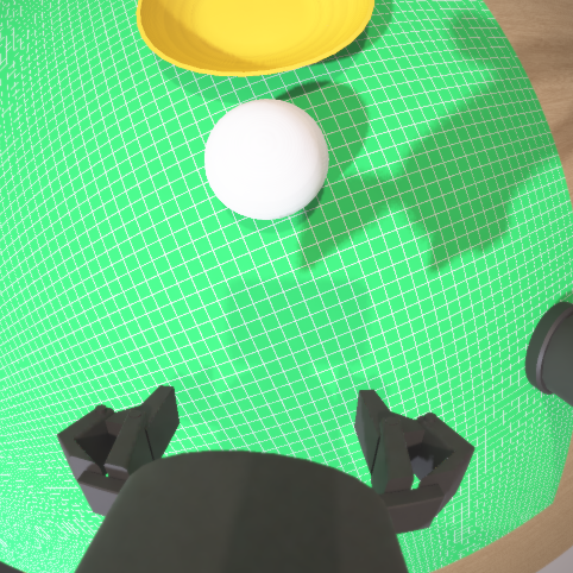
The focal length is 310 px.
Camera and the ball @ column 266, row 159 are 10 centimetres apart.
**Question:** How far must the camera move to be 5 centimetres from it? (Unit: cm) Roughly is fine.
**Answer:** 5 centimetres

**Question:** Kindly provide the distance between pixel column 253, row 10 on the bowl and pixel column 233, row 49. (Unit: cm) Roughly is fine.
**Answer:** ~3 centimetres

